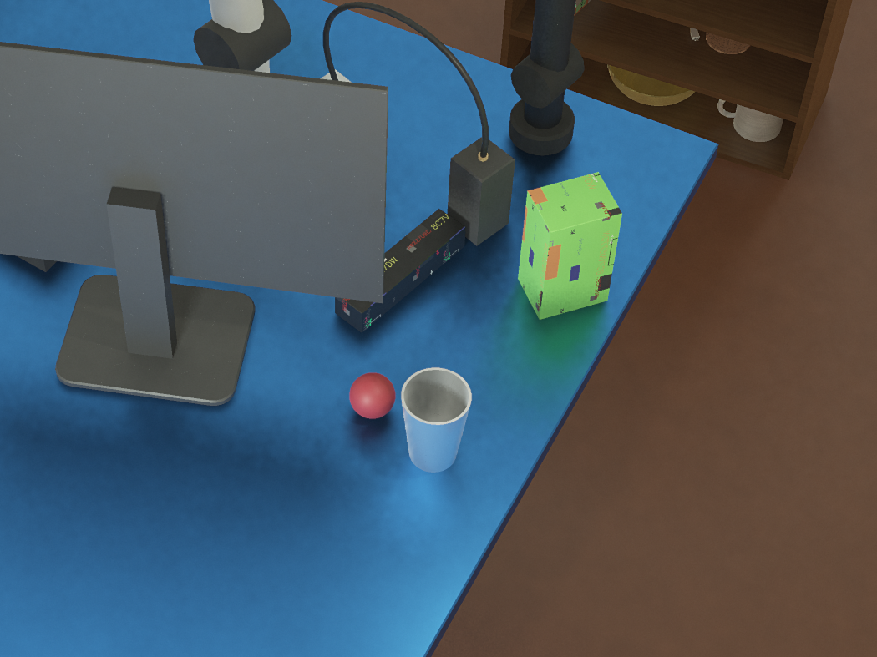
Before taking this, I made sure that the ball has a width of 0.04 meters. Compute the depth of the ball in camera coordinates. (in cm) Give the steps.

True size = 4.0 cm (given)
Edge pixels: (356, 379), (388, 411)
Size in pixels = sqrt((388 - 356)^2 + (411 - 379)^2) = 45 px
Focal length ≈ 1960 px
Depth = focal length * true size / size in pixels = 1960 * 4.0 / 45 = 174.2 cm
